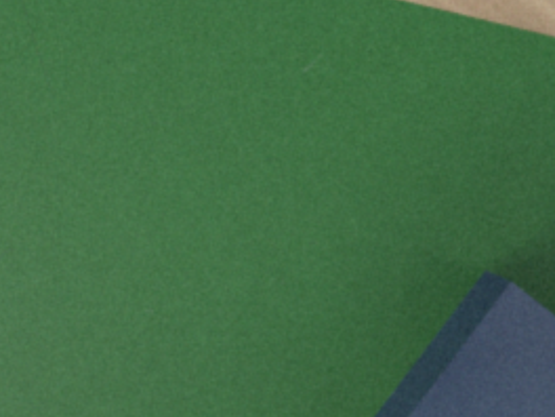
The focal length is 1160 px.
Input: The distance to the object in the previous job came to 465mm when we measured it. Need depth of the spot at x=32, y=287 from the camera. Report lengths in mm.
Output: 245
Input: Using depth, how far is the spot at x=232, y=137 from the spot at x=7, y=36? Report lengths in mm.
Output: 52
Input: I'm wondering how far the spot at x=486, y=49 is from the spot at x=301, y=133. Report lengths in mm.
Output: 43
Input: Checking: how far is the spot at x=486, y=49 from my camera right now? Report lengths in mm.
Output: 242
